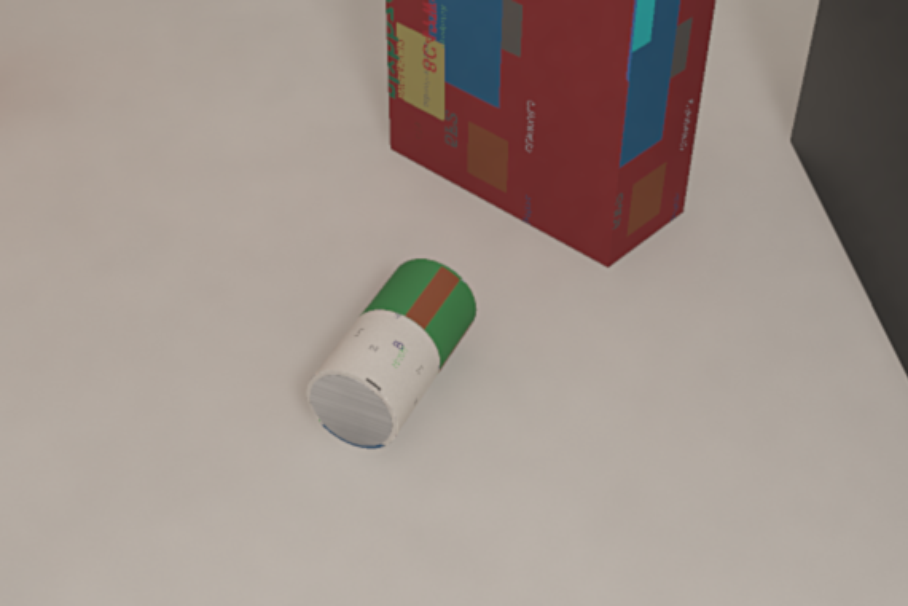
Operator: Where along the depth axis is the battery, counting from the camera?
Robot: 34 centimetres
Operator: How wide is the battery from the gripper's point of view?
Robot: 2.5 centimetres
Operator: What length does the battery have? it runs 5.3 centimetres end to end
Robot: 5.3 centimetres
